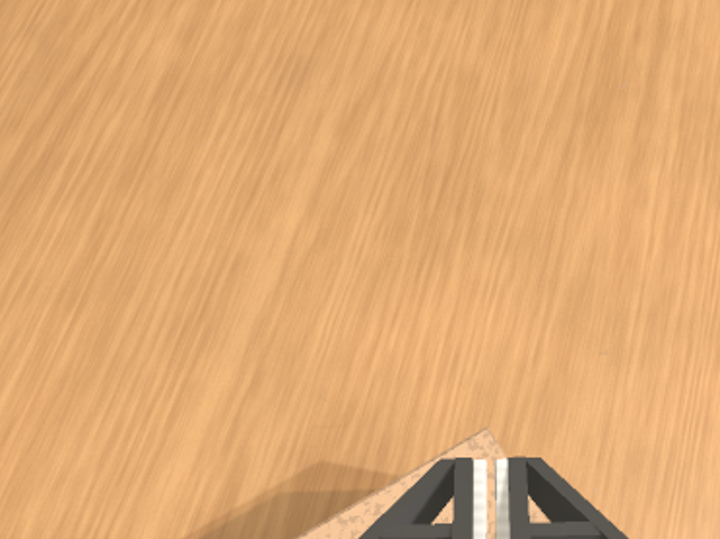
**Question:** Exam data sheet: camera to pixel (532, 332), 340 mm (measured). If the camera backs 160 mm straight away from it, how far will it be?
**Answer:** 500 mm

